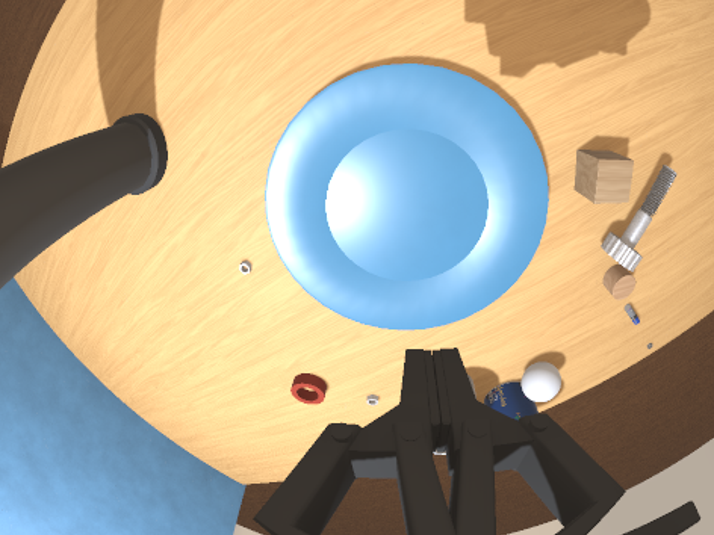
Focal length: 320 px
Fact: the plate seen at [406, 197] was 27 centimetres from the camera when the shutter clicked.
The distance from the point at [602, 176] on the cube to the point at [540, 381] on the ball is 24.6 centimetres.
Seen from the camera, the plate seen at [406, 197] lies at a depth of 27 centimetres.
